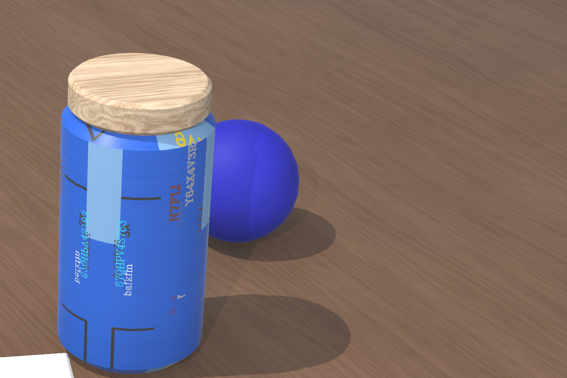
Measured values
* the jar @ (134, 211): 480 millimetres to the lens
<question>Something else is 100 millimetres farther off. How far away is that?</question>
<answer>580 millimetres</answer>
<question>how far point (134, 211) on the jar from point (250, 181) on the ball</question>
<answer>101 millimetres</answer>
